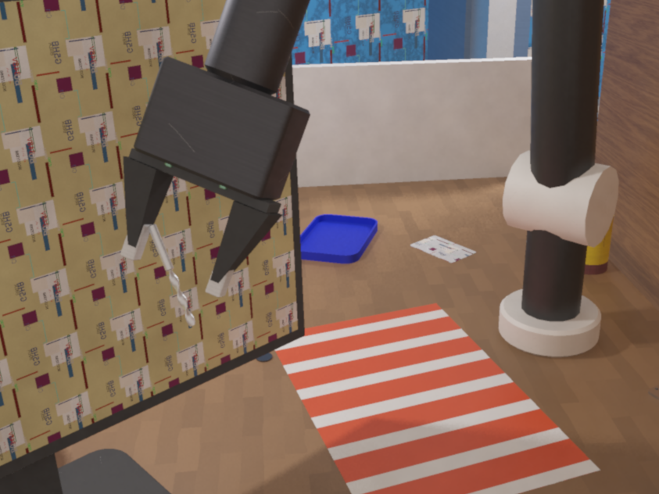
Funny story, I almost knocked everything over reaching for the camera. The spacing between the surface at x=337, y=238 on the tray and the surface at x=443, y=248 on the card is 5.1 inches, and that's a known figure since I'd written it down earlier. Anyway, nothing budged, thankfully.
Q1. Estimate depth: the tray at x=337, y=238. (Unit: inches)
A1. 38.7 inches

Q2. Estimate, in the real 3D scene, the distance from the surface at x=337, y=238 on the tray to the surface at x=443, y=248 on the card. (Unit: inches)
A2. 5.1 inches

